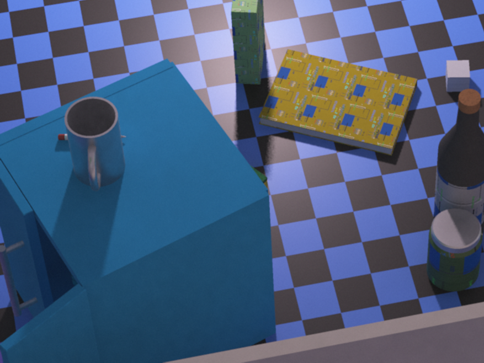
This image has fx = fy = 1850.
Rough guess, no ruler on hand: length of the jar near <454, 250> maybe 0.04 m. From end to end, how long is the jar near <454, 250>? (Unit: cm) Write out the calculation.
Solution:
Depth ≈ 262.2 cm
Opposite edges: (450, 291), (458, 208)
Size in pixels = √((458 - 450)² + (291 - 208)²) = 83 px
Actual size = depth · size in pixels / focal length = 262.2 · 83 / 1850 = 11.8 cm
